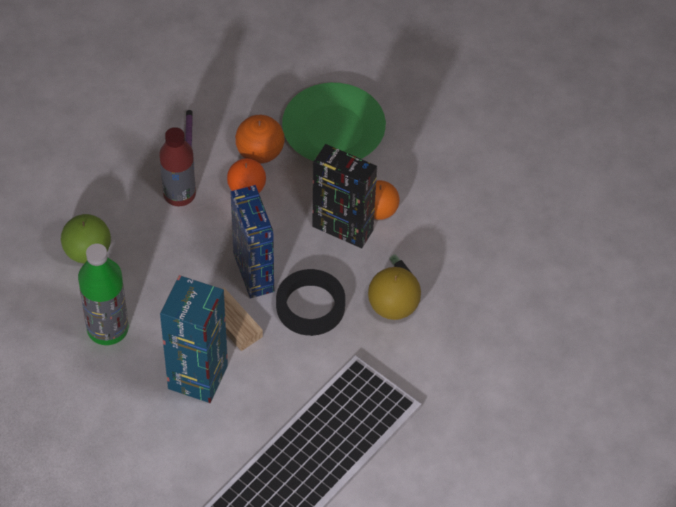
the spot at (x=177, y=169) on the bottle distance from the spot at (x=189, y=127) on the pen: 0.6 ft
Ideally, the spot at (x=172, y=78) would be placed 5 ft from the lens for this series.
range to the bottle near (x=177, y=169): 10 ft
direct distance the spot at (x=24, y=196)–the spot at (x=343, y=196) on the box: 1.7 ft
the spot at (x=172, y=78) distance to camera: 10.8 ft
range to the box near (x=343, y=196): 9.9 ft
